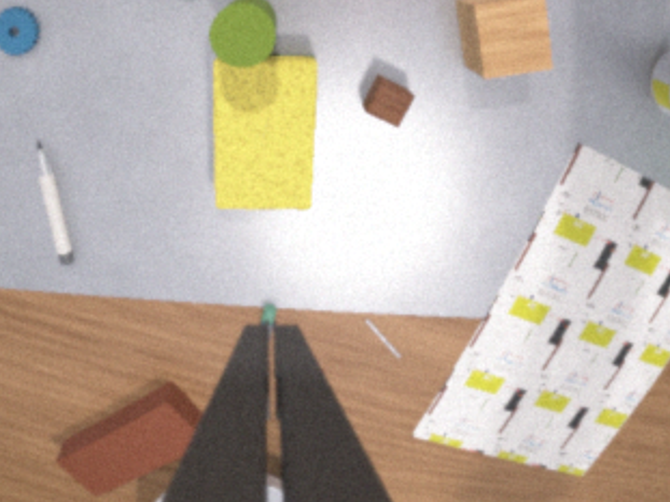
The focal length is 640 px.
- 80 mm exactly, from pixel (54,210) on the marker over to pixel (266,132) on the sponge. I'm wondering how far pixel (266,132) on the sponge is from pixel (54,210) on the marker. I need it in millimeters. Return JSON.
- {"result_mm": 80}
